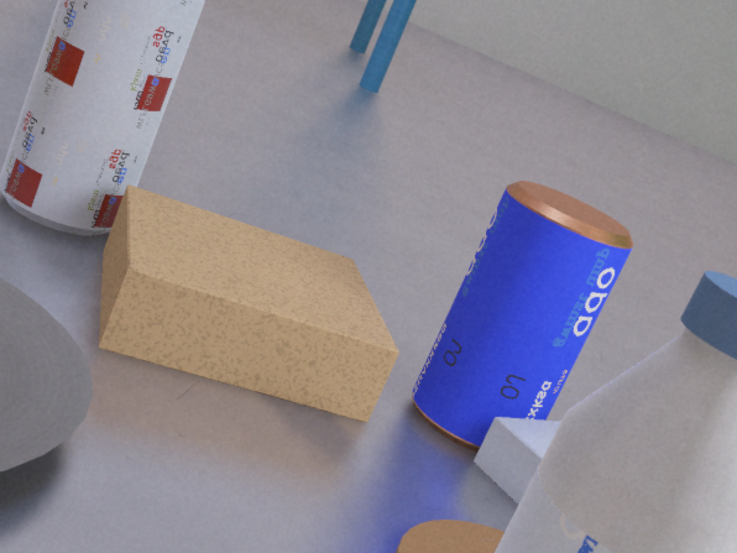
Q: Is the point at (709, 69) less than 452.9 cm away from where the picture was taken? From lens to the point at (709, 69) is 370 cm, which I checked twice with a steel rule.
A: yes
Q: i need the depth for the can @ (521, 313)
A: 63.4 cm
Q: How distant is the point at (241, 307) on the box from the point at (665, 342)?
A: 61.1 cm
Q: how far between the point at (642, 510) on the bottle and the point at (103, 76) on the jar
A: 47.1 cm
